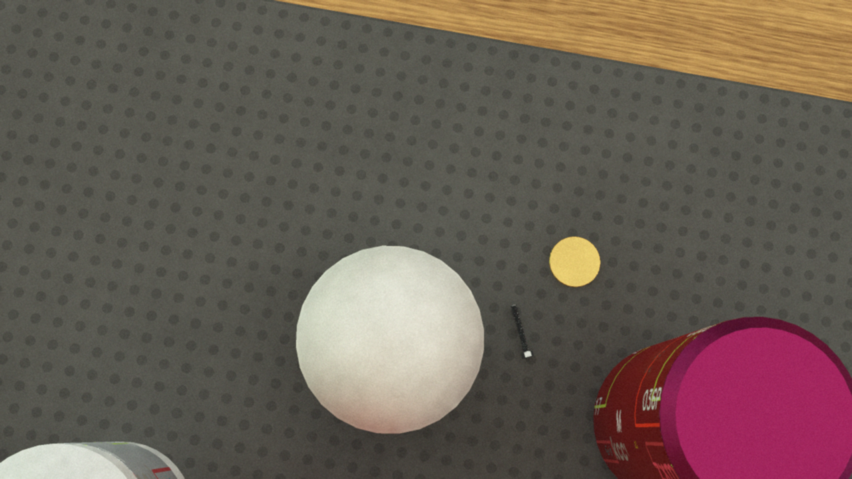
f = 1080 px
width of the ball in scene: 7 cm
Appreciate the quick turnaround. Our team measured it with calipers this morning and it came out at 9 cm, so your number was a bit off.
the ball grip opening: 9 cm
